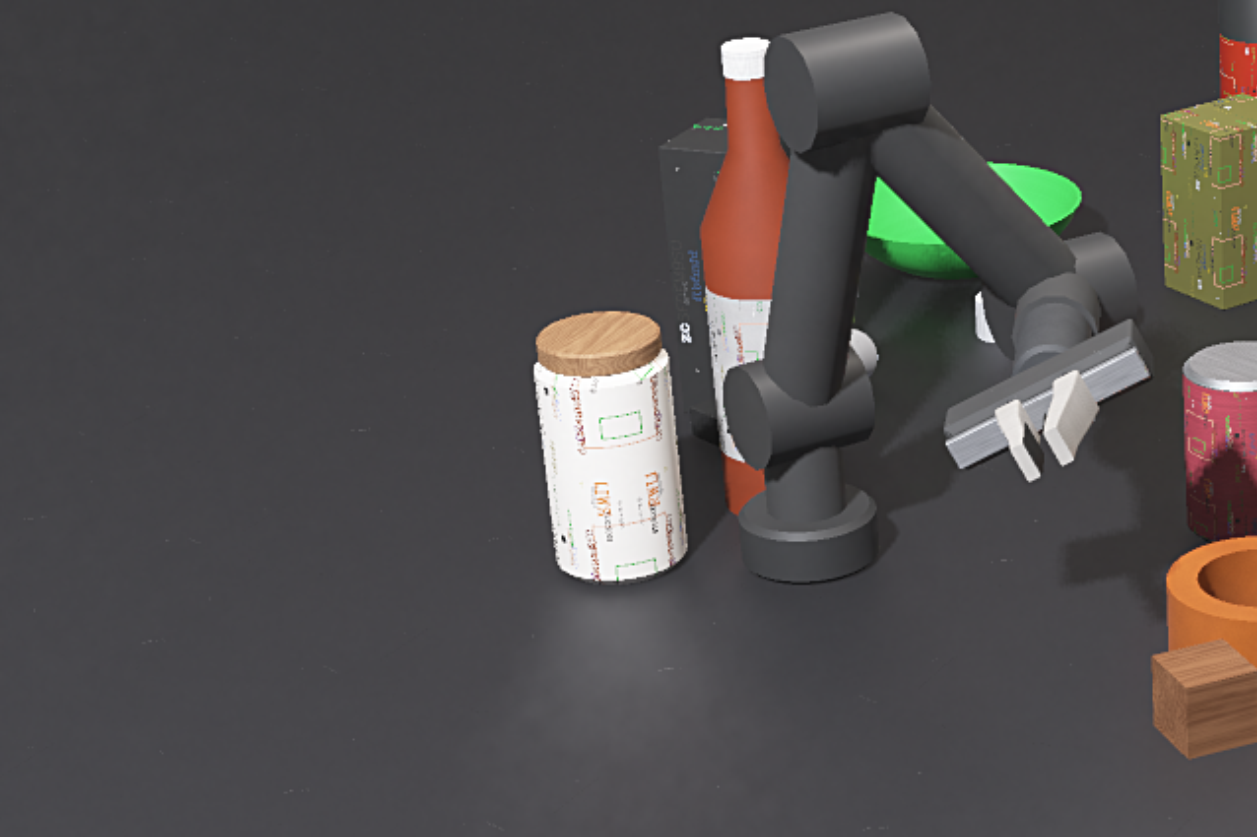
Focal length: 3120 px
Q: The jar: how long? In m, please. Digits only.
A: 0.17
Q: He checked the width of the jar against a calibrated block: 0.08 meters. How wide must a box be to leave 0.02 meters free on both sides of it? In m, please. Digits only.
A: 0.12
